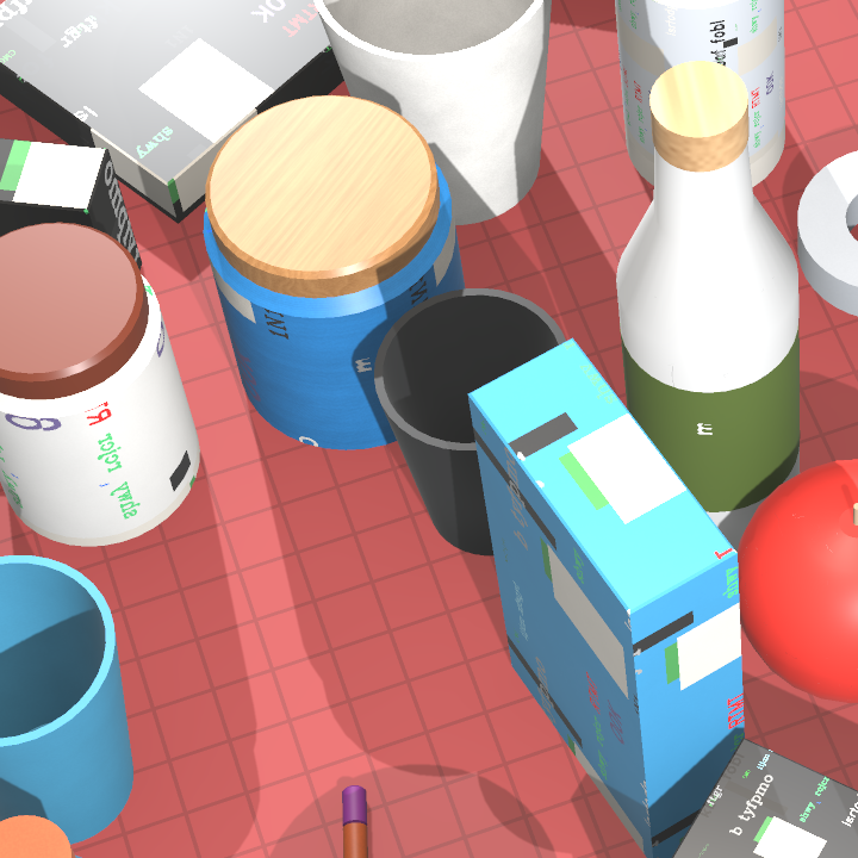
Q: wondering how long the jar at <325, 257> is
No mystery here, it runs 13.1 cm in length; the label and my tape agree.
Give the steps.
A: Actual span: about 13.1 cm (from the question)
No estimate is needed, so the answer is 13.1 cm.
